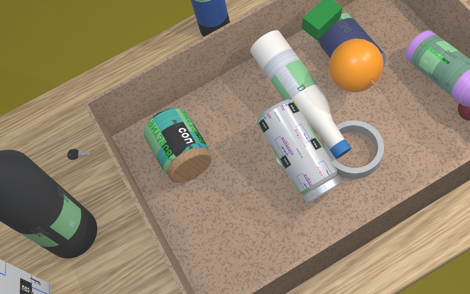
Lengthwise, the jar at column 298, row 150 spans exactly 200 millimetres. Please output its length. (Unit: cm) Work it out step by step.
Actual span ≈ 20.0 cm, as given
No estimate is needed, so the answer is 20.0 cm.
